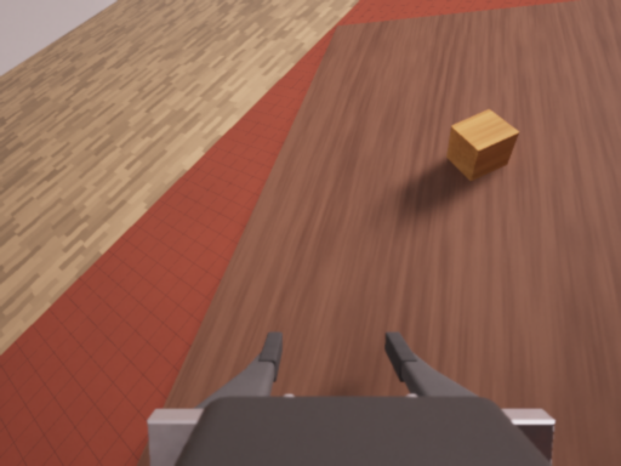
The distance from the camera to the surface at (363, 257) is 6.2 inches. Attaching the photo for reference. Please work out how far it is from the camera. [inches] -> 6.2 inches
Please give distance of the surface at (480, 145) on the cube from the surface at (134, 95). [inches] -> approx. 79.3 inches
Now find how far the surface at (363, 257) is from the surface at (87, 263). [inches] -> approx. 49.1 inches
